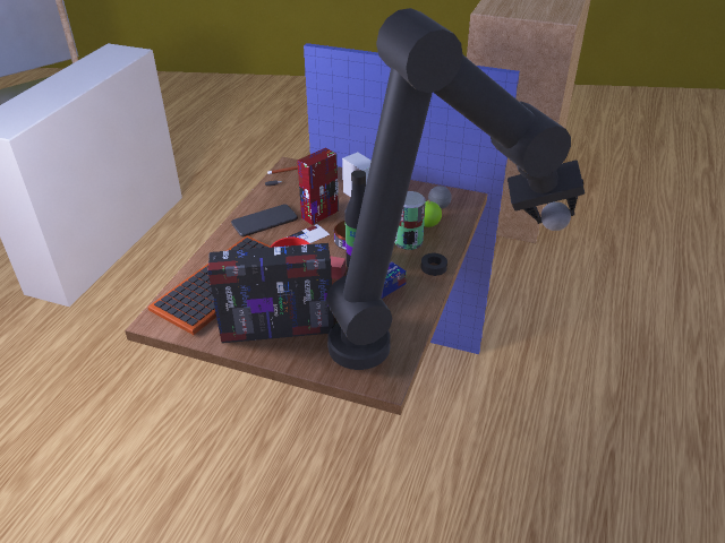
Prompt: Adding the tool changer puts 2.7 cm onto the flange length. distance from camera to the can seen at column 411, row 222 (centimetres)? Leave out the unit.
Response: 152.9

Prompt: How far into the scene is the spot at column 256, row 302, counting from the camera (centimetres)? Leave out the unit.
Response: 129.6

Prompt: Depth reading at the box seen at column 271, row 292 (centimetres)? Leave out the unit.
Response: 128.5

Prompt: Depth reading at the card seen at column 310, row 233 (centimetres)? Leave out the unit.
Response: 163.4

